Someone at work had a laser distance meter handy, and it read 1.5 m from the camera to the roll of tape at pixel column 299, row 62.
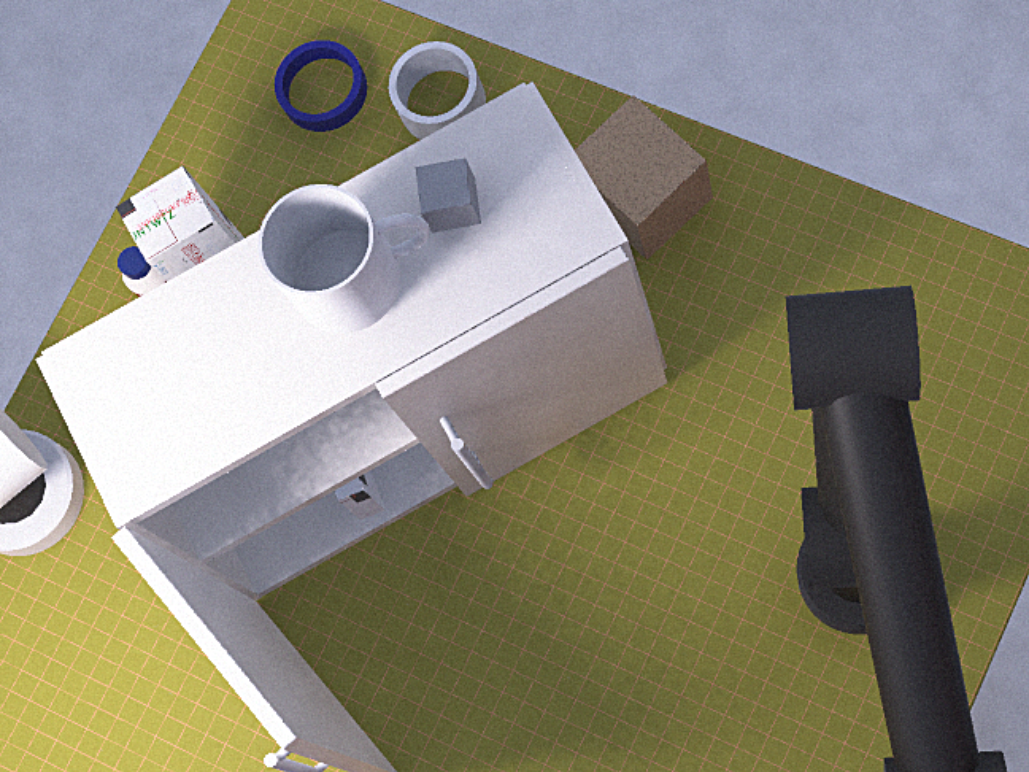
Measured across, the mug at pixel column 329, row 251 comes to 0.1 m.
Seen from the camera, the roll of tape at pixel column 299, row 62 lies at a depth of 1.5 m.
